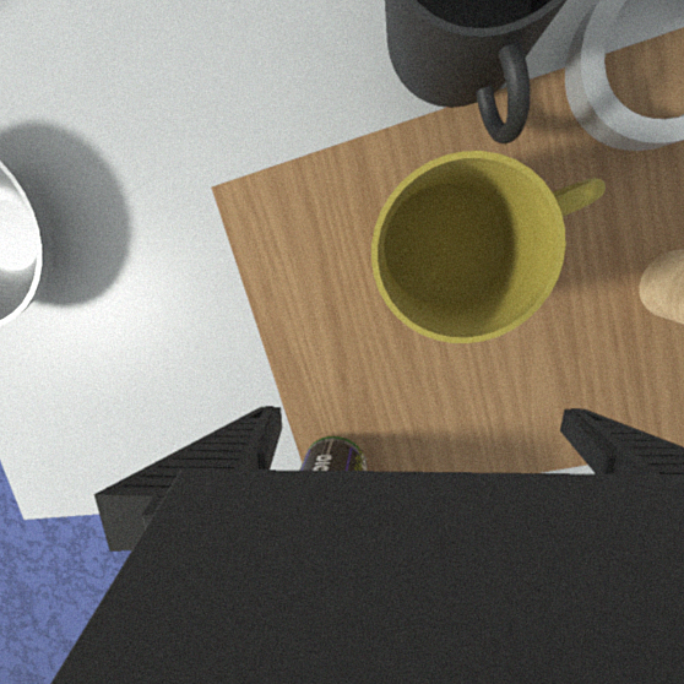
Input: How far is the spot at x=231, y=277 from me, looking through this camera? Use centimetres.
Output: 32.7 centimetres
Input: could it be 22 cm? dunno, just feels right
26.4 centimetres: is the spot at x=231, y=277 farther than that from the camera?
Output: yes
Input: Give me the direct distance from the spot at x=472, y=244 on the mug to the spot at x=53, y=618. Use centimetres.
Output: 180.3 centimetres
